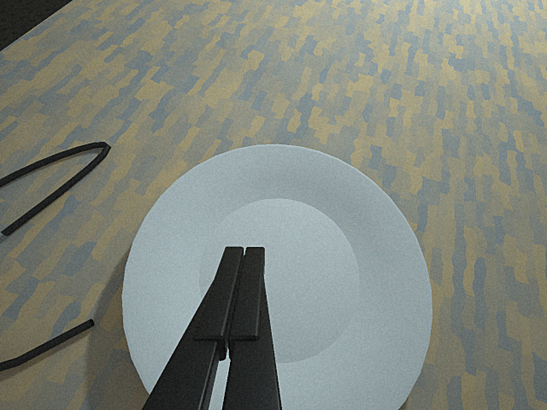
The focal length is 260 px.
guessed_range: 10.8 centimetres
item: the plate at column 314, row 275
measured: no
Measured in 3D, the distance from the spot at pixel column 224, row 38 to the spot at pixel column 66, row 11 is 23.3 centimetres.
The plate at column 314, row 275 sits 23.4 centimetres from the camera.
